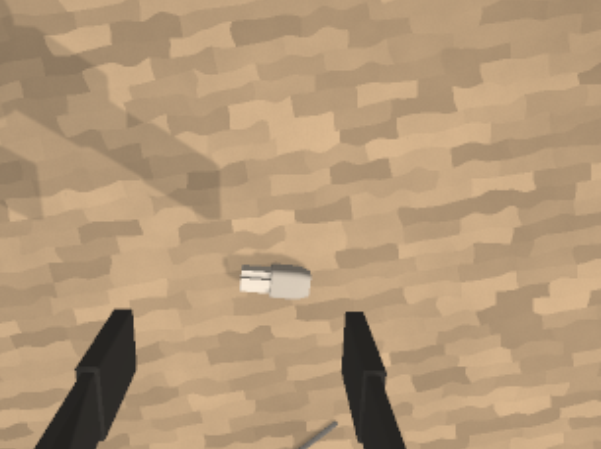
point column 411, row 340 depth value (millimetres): 249
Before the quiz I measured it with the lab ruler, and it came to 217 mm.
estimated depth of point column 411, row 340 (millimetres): 217
